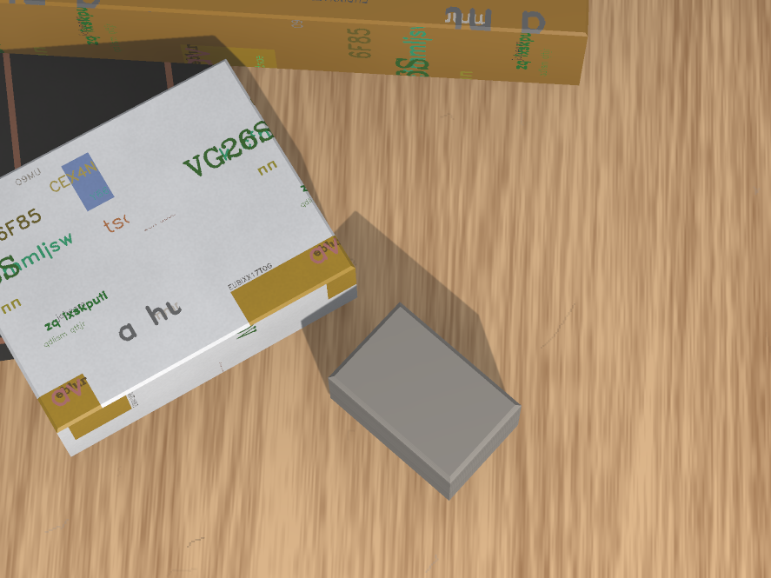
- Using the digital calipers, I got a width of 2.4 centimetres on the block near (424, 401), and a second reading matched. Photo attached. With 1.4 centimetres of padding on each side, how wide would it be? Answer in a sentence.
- Going by the figure you gave, it's 5.2 centimetres.
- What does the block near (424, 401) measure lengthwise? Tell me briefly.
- 3.5 centimetres end to end.
